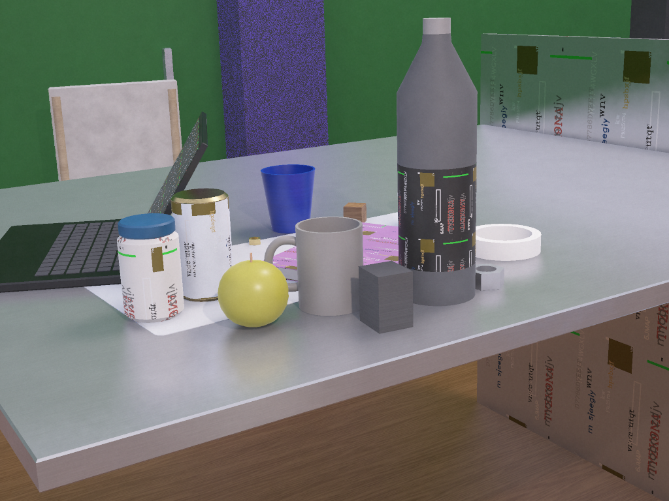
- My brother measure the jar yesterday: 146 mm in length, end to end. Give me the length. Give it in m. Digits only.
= 0.146
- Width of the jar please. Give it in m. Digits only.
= 0.08
